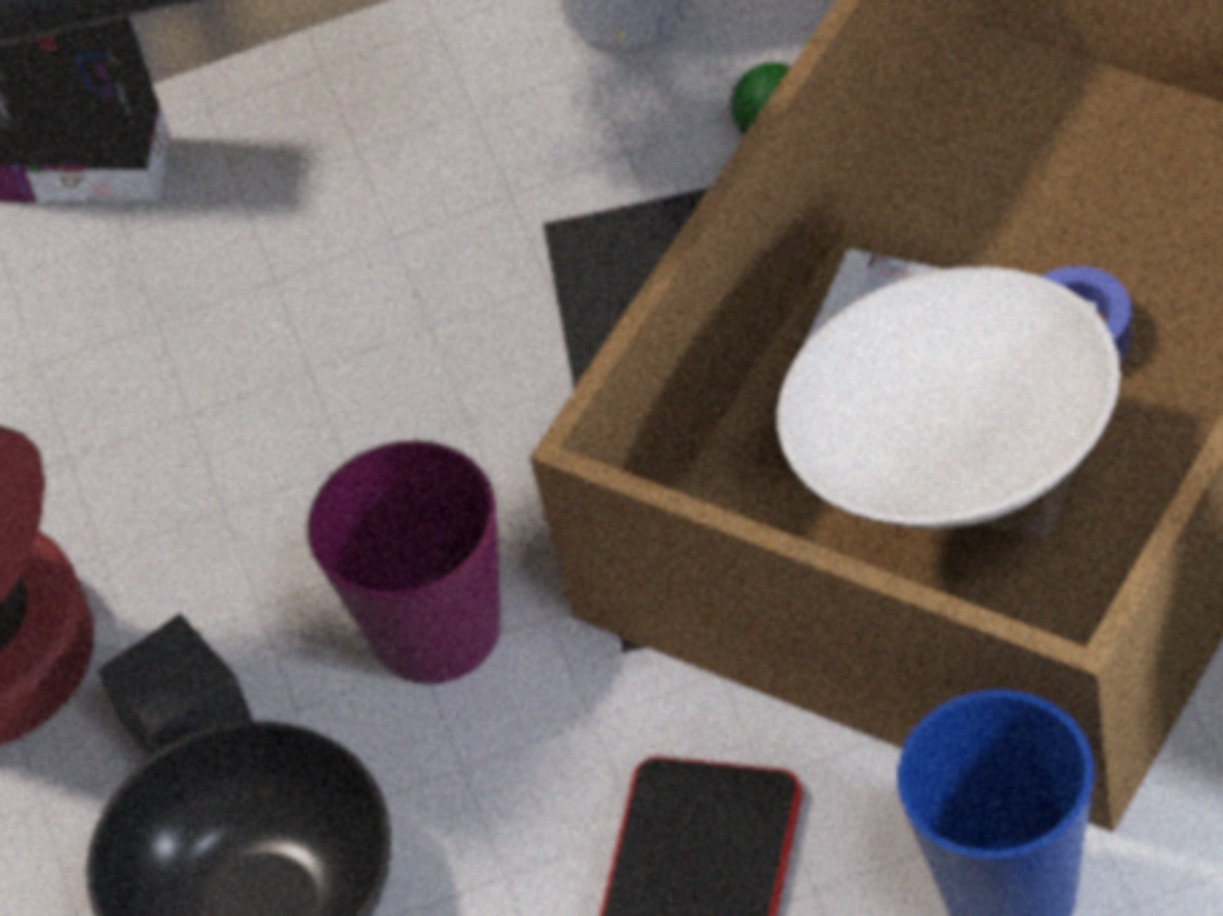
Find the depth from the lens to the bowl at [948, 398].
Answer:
1.83 m
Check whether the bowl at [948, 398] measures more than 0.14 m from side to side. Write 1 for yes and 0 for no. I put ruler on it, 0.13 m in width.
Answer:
0
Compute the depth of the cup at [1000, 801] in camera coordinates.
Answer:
1.66 m
